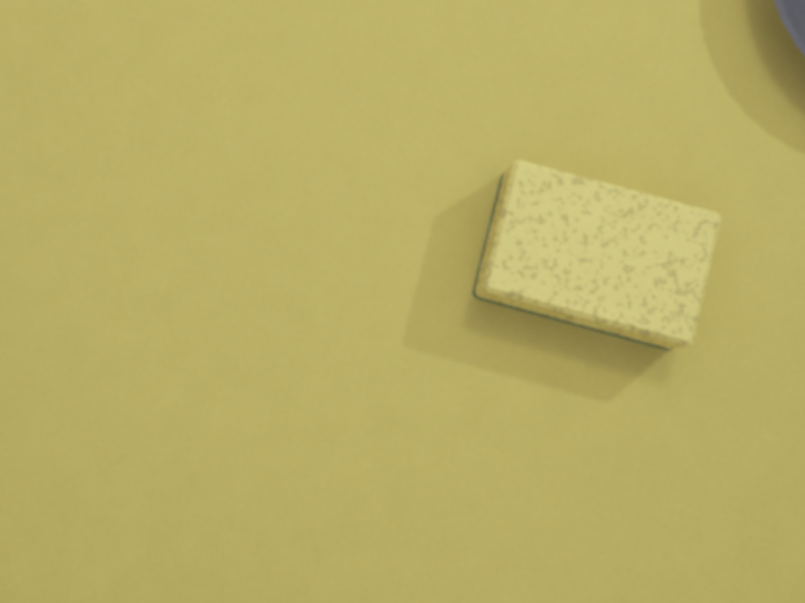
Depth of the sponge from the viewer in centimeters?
Somewhere near 57.8 centimeters.

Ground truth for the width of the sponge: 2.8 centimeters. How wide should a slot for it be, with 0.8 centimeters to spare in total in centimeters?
That would be 3.6 centimeters.

